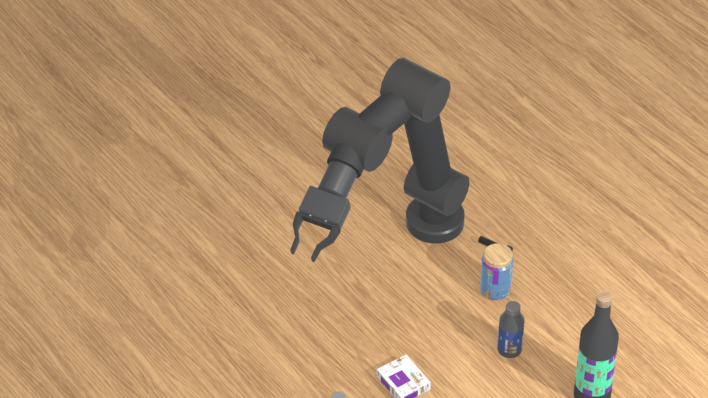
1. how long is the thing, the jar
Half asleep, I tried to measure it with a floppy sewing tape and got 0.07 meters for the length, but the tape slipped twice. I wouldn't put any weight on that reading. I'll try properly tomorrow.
Approximately 0.13 meters
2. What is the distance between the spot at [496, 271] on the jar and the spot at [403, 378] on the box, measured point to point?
Approximately 0.31 meters
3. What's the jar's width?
Approximately 0.07 meters
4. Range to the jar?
Approximately 4.72 meters
